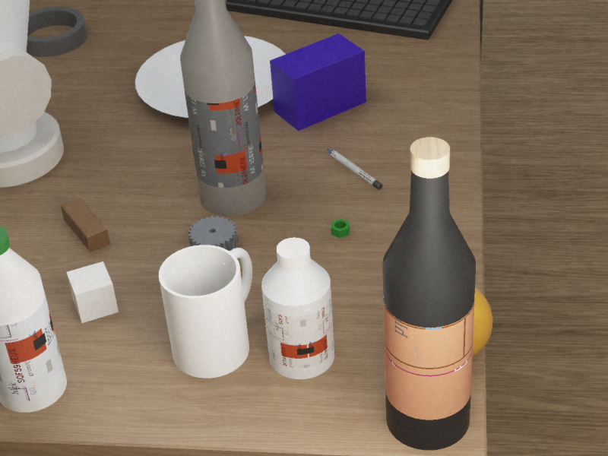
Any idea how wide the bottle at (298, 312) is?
6 centimetres
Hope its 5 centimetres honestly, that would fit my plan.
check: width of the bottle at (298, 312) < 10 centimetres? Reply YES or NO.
YES
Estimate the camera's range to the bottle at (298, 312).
111 centimetres
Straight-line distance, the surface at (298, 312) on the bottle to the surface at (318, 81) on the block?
44 centimetres
